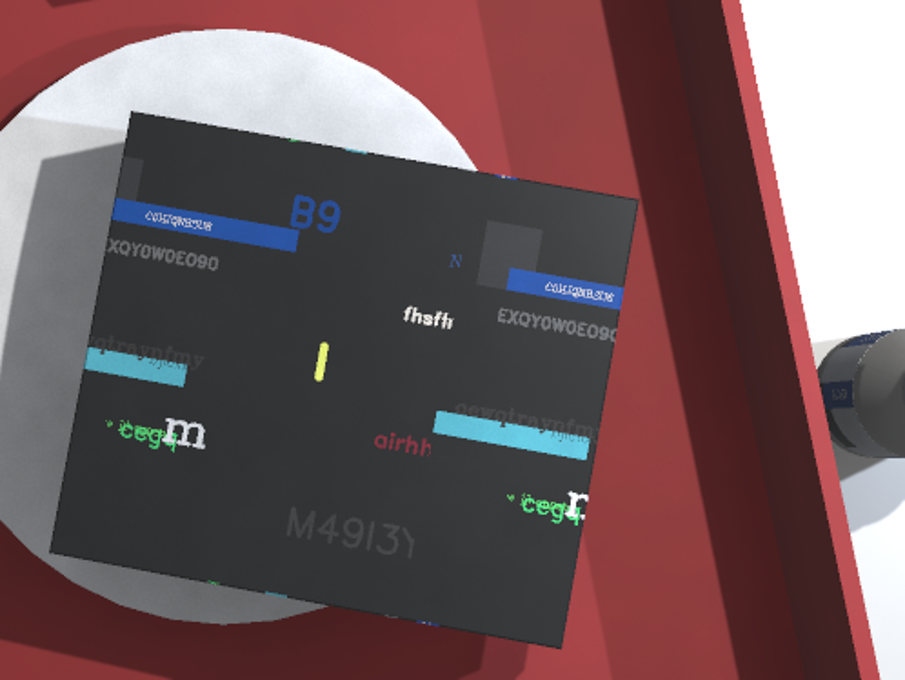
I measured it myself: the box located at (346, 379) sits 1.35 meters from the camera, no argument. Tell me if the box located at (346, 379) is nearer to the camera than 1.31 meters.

No.

